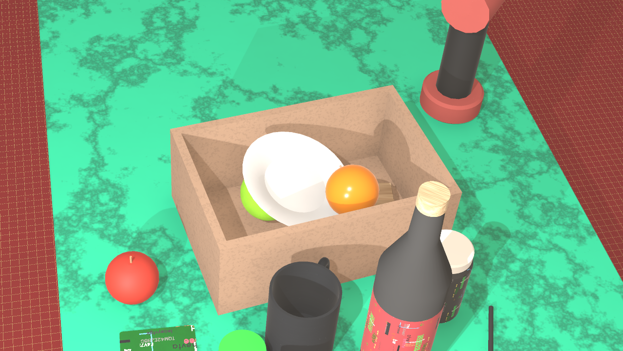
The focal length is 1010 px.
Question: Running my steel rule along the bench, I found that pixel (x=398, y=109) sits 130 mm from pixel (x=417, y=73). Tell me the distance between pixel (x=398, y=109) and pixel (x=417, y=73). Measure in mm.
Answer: 130

